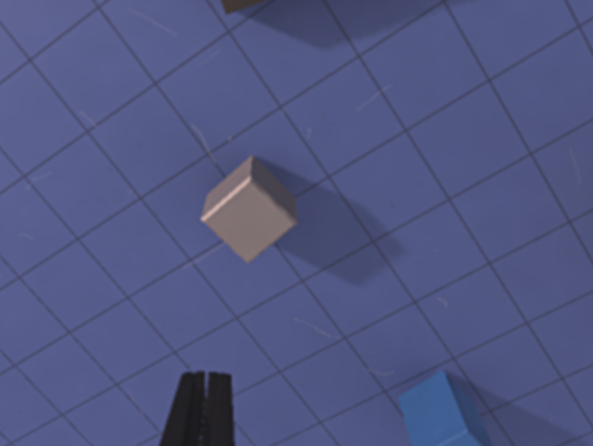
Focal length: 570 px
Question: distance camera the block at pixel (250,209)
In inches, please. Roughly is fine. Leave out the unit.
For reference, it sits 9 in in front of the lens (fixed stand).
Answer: 9

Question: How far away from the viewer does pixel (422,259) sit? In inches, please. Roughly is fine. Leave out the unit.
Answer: 11

